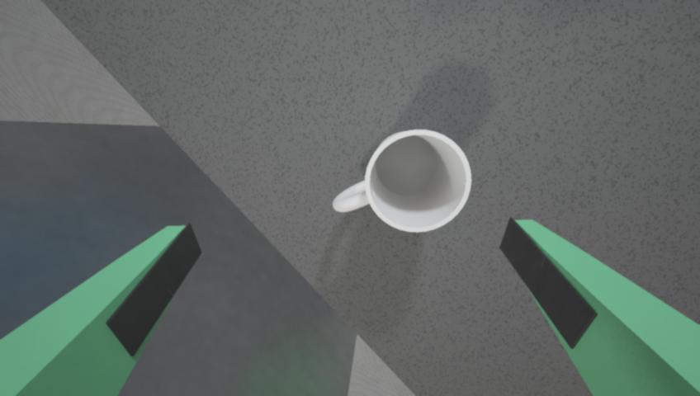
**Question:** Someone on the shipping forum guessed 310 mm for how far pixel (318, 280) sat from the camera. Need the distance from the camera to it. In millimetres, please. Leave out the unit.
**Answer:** 330

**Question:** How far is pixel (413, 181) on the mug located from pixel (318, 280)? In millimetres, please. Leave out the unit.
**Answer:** 162

